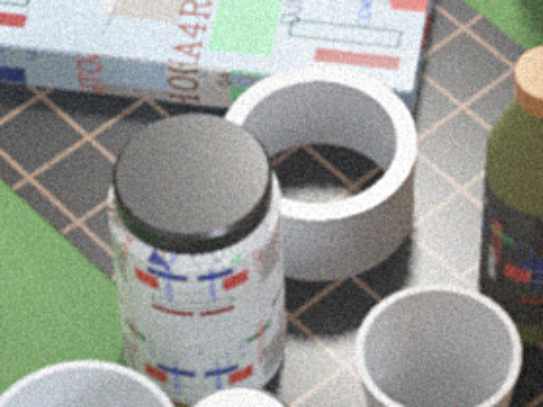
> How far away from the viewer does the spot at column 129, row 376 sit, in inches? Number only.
45.8
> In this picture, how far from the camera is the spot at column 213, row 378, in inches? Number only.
48.7
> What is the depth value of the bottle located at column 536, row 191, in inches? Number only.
46.8
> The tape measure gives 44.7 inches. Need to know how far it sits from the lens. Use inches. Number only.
44.7
